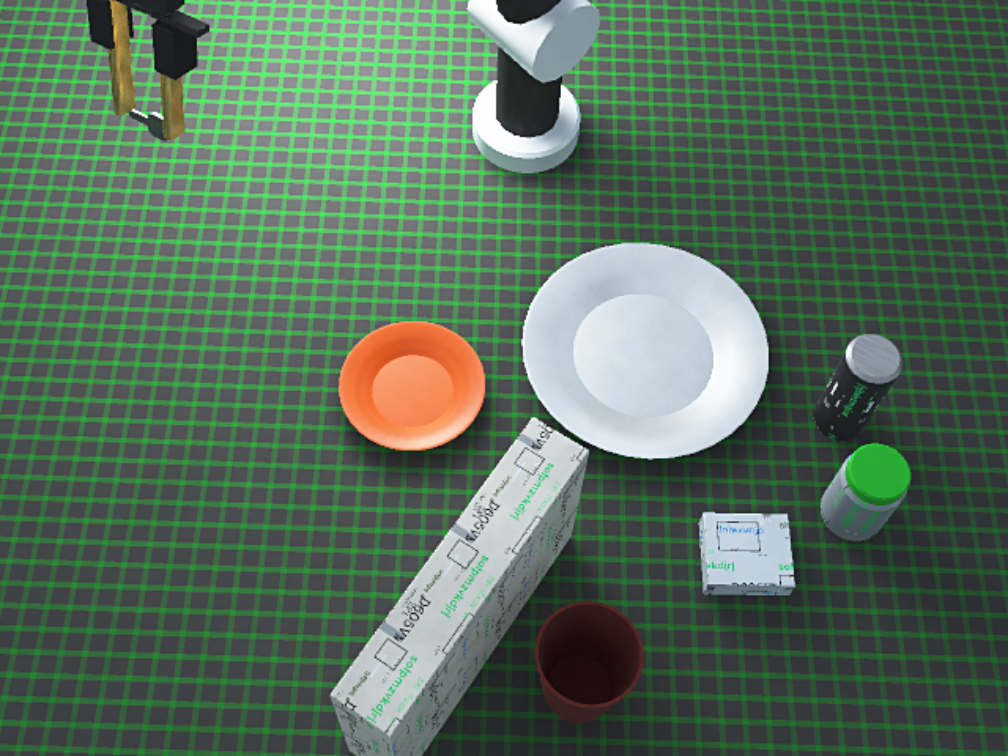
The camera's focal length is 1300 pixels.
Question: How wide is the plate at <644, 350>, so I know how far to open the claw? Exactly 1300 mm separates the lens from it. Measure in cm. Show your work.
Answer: Depth ≈ 130.0 cm (given)
Endpoints: (523, 350), (767, 350)
Size in the image = 767 − 523 = 244 px
Physical size = depth × size in the image / focal length = 130.0 × 244 / 1300 = 24.4 cm
